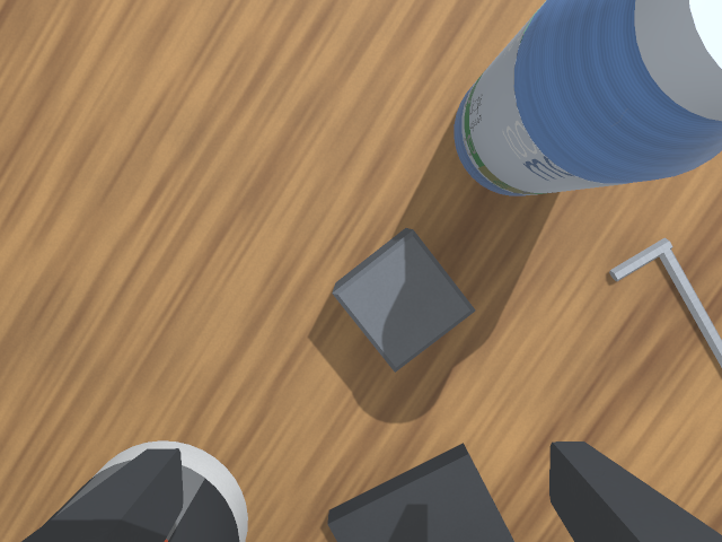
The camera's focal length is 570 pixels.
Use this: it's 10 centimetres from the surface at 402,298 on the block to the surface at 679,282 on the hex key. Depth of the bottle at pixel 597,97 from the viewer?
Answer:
9.4 centimetres
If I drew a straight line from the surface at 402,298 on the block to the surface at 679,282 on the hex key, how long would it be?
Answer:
10 centimetres
